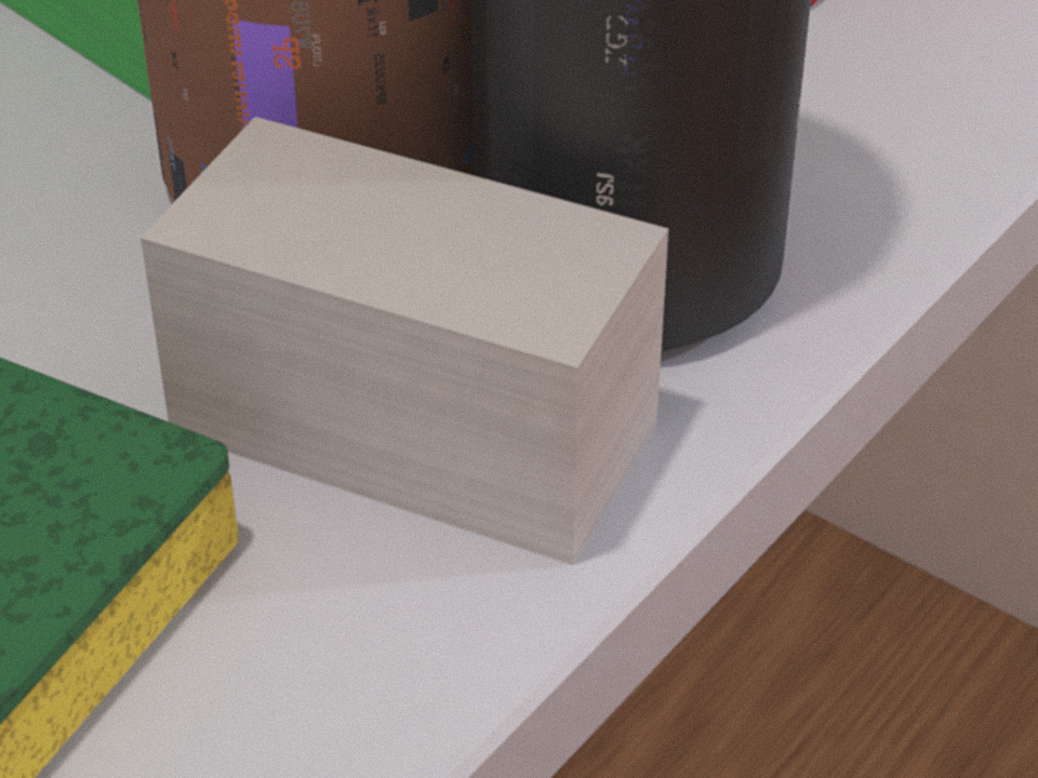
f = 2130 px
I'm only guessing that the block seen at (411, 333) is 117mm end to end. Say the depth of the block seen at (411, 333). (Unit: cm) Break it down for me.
Real size ≈ 10.6 cm
Edge pixels: (145, 268), (656, 406)
Size in pixels = √((656 - 145)² + (406 - 268)²) = 529 px
Distance from the camera = focal length × real size / size in pixels = 2130 × 10.6 / 529 = 42.7 cm
